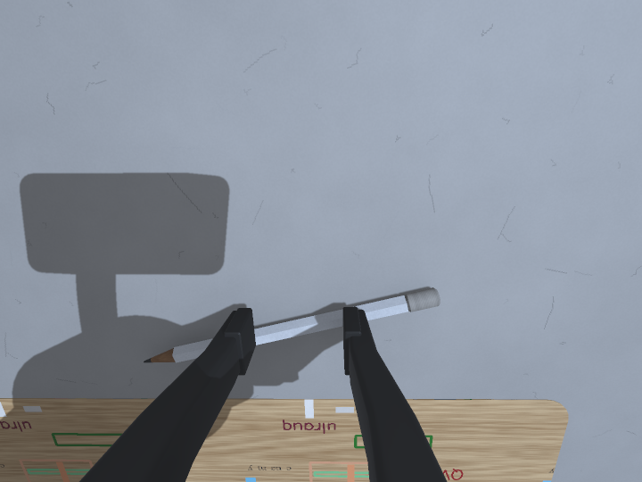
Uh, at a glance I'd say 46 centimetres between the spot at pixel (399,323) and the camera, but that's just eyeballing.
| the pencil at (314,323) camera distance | 14 centimetres |
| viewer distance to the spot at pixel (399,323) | 15 centimetres |
